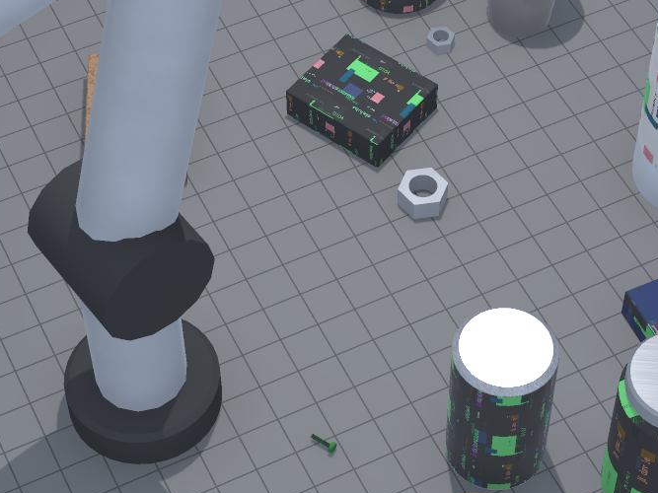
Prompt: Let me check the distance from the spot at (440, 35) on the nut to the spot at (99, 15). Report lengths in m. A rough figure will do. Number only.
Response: 0.3

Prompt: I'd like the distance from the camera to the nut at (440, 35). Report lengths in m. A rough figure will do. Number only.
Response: 1.5

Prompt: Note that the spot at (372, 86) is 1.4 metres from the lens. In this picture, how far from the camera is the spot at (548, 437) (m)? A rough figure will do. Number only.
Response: 1.3

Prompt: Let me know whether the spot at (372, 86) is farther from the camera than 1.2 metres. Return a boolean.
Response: true

